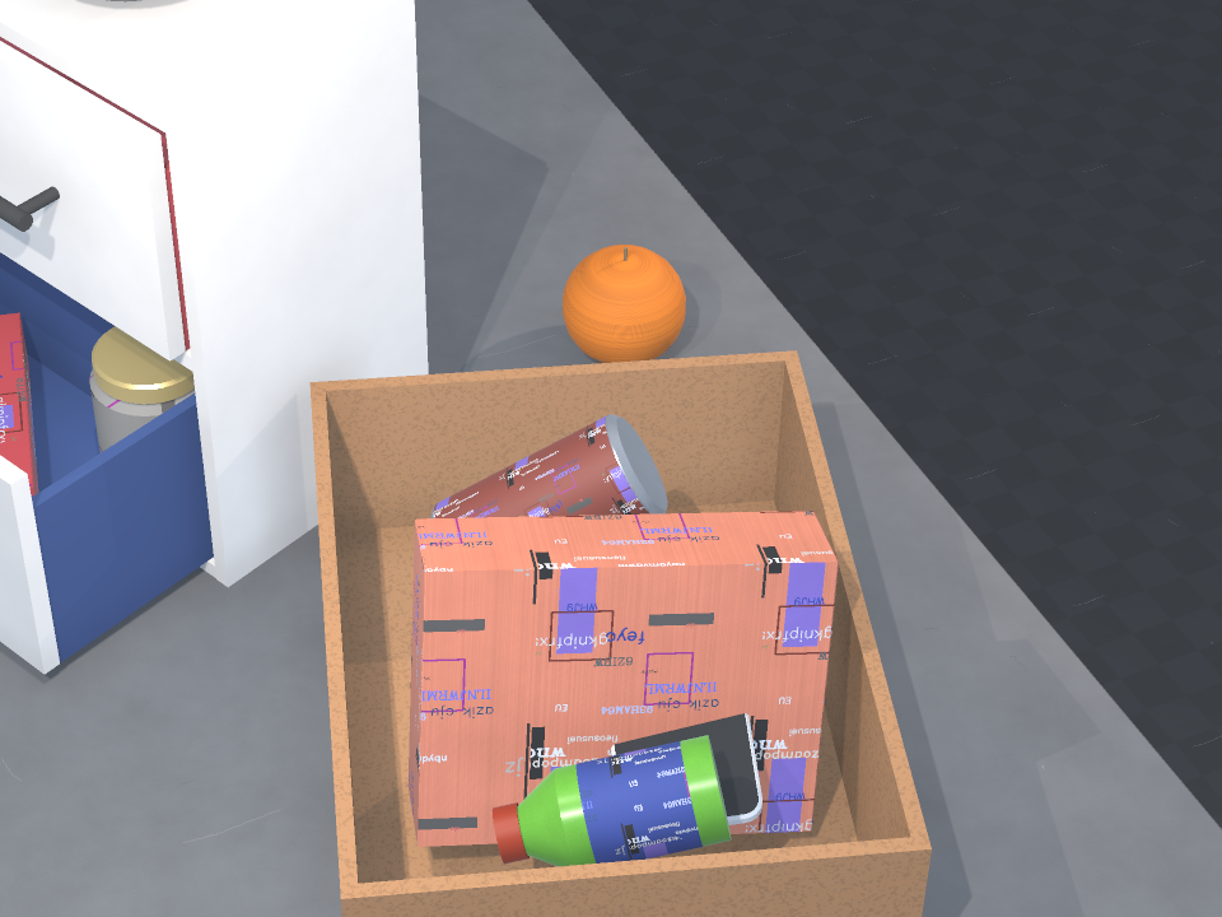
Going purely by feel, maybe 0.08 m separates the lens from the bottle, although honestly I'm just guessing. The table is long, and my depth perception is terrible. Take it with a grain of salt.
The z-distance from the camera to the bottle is 1.39 m.
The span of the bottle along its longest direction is 0.12 m.
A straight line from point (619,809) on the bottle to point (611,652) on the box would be 0.09 m long.
